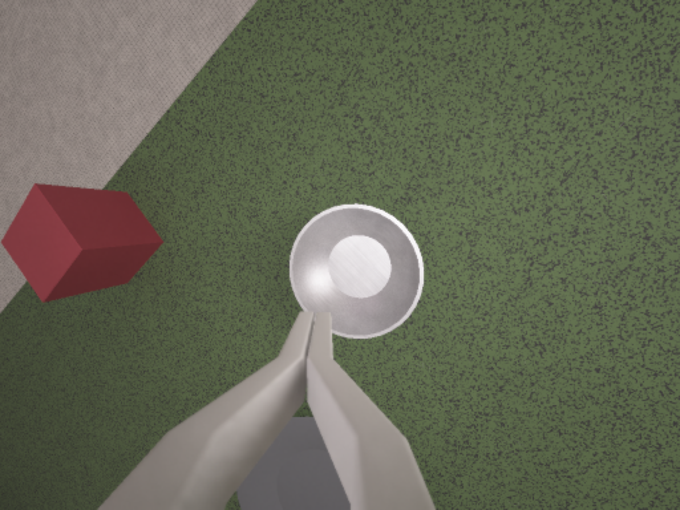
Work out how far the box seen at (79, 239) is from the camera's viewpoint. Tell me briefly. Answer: Approximately 22.8cm.
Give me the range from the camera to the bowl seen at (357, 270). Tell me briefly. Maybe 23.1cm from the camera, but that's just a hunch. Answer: About 23.9cm from the camera.
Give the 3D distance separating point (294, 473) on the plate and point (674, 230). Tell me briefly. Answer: Close to 41.5cm.
